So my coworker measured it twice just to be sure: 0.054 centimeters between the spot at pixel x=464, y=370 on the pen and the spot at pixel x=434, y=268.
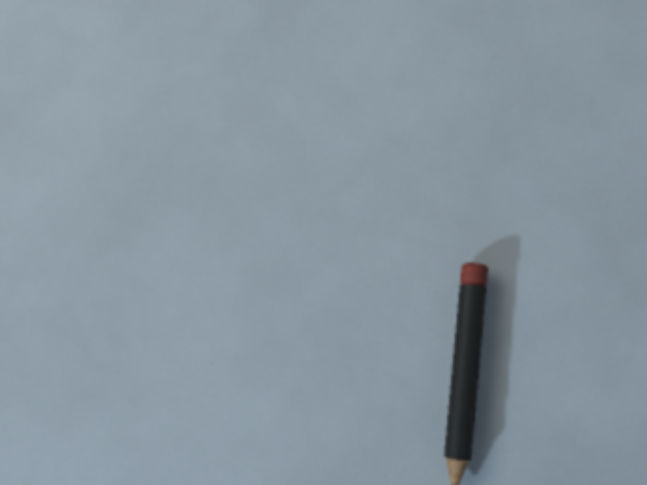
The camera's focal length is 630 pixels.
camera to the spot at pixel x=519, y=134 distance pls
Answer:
approx. 25.3 centimeters
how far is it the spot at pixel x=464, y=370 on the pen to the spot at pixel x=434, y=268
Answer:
I think there's been a mix-up: it looks like 4.3 centimeters, not 0.054 centimeters.
